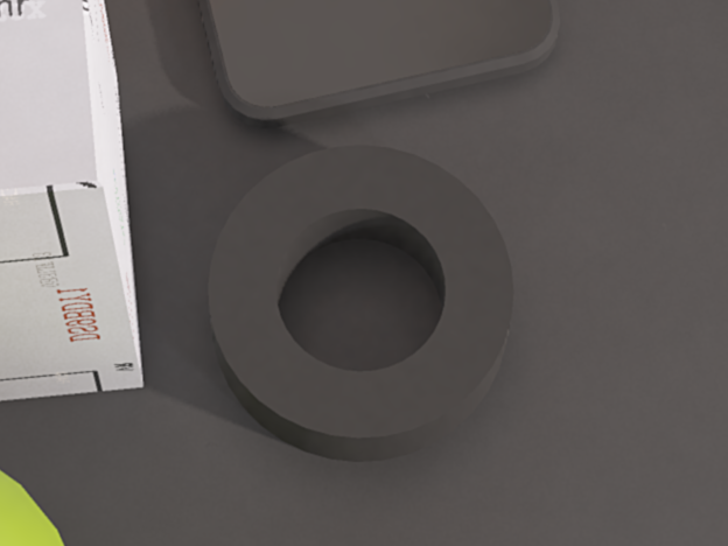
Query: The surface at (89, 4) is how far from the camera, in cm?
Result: 52.5 cm or so.
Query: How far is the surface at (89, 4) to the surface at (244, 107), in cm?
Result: About 11.4 cm apart.
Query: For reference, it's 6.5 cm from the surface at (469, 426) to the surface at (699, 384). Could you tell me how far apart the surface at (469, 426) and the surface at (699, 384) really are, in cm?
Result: It comes to 6.5 cm.
